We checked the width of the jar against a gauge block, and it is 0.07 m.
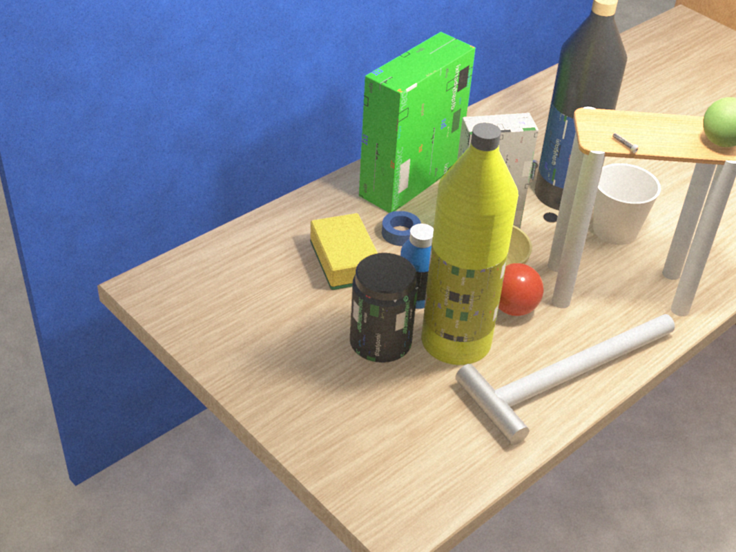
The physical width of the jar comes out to 0.07 m.
